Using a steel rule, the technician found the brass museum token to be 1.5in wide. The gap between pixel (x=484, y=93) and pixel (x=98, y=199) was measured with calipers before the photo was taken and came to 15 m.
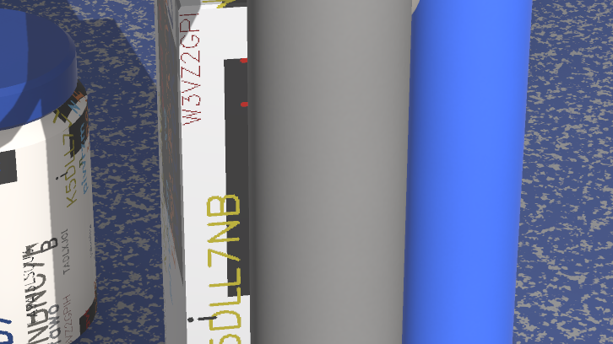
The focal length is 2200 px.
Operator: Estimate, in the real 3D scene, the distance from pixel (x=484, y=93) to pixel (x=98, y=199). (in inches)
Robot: I think there's been a mix-up: it looks like 14.7in, not 15 m.
